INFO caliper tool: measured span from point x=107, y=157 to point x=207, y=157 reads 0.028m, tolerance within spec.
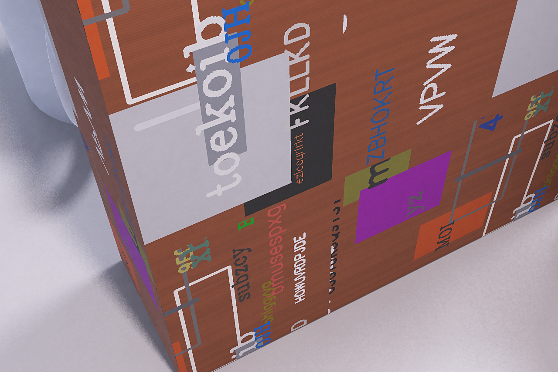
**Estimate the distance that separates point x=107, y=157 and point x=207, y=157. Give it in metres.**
0.028m

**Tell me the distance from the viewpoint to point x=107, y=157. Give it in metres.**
~0.171m

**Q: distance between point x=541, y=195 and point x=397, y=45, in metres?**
~0.129m

